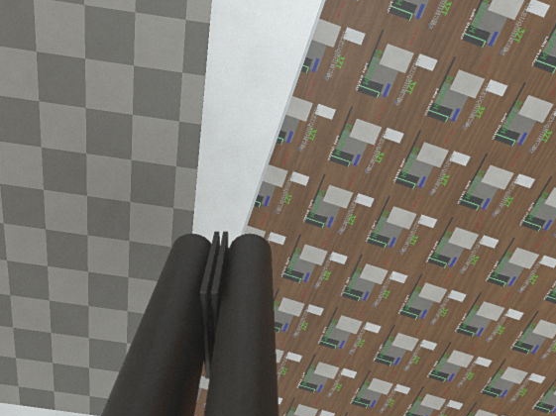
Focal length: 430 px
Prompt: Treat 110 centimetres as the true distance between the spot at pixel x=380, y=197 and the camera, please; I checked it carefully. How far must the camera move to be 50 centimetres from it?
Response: 60 centimetres

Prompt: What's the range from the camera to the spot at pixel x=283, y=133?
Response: 104.3 centimetres

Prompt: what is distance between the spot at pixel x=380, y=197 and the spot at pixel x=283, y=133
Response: 29.2 centimetres

